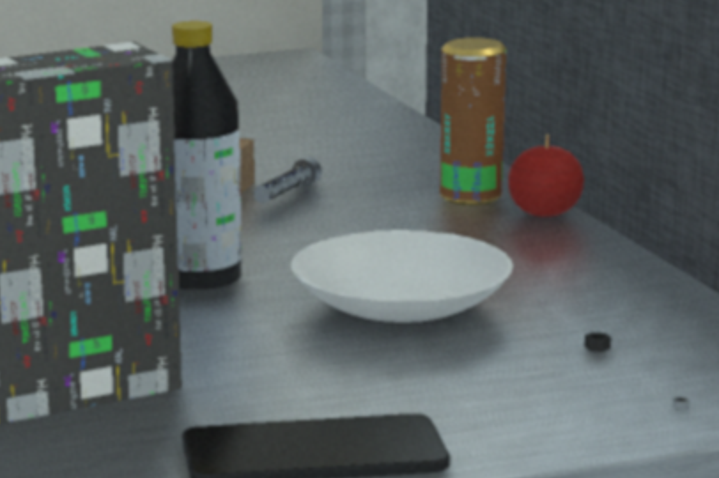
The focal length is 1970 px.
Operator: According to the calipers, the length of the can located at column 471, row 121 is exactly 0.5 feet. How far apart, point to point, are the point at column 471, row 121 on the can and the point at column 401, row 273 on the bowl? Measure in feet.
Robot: 0.8
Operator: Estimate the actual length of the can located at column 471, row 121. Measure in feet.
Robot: 0.5
